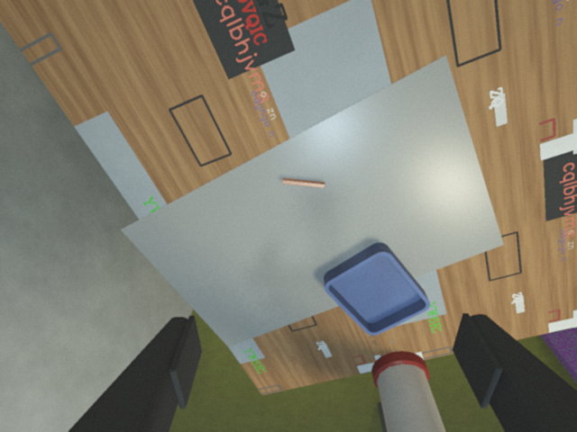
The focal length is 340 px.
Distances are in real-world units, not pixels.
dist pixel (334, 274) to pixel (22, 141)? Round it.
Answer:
Approximately 60 cm.
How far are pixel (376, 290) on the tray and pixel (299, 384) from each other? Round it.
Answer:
Approximately 25 cm.
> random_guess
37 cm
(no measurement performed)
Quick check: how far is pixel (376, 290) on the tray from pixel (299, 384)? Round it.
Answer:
Approximately 25 cm.
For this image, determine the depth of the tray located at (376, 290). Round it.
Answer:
Approximately 48 cm.
